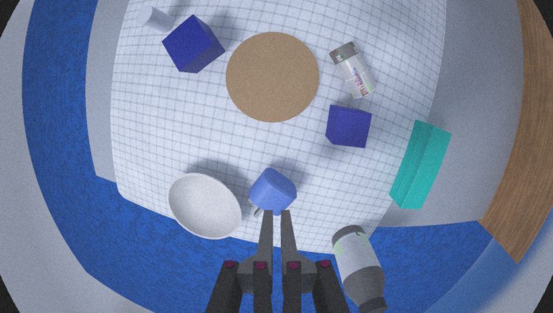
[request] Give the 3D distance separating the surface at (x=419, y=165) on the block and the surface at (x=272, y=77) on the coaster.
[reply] about 0.181 m
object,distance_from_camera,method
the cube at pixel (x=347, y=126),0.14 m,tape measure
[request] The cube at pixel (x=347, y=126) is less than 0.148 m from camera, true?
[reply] yes
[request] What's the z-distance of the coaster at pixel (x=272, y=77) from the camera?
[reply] about 0.153 m
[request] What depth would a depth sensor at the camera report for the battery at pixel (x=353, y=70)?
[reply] about 0.13 m
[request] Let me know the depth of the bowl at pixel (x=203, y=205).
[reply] about 0.203 m
